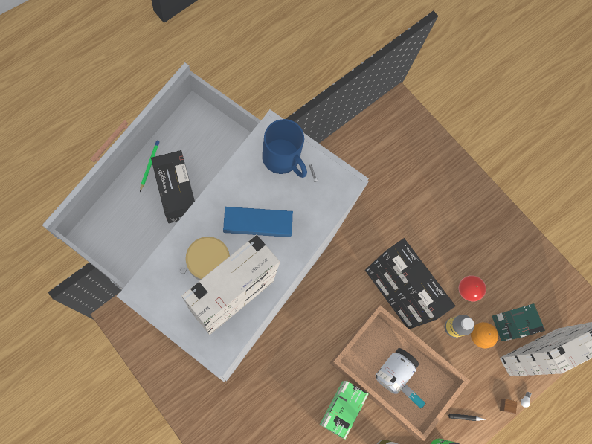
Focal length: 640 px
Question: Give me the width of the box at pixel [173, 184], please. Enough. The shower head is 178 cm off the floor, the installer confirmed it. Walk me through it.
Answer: Distance ≈ 133.4 cm
Endpoints: (159, 190), (190, 183)
Size in pixels = √((190 − 159)² + (190 − 183)²) = 32 px
Actual size = distance × size in pixels ÷ focal length = 133.4 × 32 ÷ 640 = 6.7 cm
